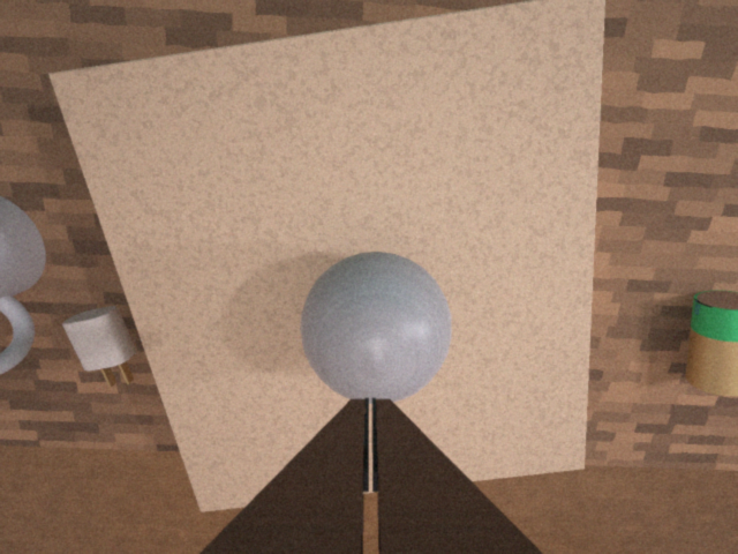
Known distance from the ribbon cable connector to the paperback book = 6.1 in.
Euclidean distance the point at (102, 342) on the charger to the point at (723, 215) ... 15.8 in
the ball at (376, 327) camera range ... 5.8 in
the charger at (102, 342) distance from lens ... 10.1 in
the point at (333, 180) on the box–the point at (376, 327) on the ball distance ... 3.2 in
